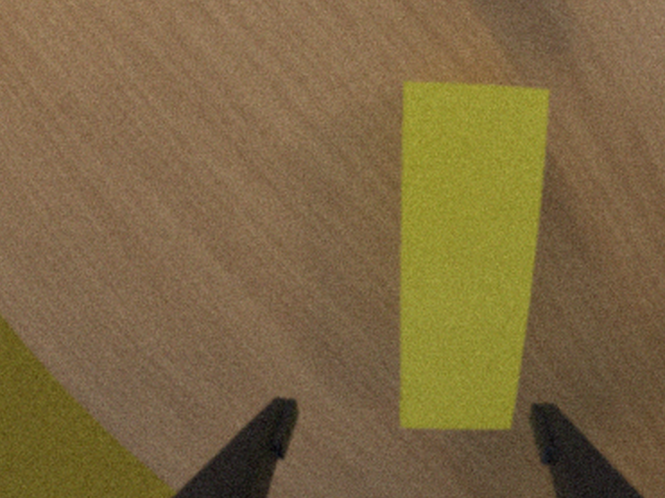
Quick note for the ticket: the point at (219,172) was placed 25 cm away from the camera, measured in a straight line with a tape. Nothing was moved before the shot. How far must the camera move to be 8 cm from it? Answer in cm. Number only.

17

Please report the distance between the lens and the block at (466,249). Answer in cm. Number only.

16.9

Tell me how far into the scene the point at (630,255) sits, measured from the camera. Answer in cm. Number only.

22.1

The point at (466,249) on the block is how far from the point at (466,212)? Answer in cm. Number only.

1.4

